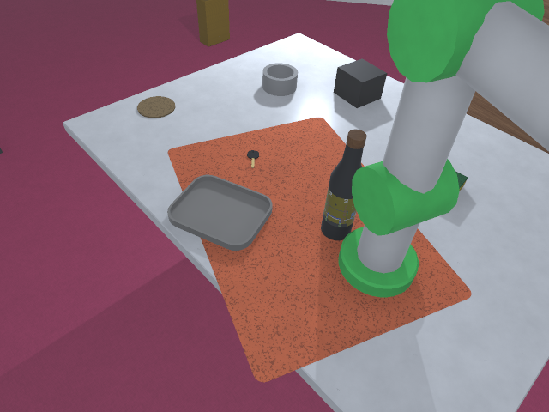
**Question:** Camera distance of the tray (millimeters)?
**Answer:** 844 millimeters

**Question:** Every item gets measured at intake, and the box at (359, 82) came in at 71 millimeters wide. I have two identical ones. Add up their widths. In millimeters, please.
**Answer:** 142 millimeters

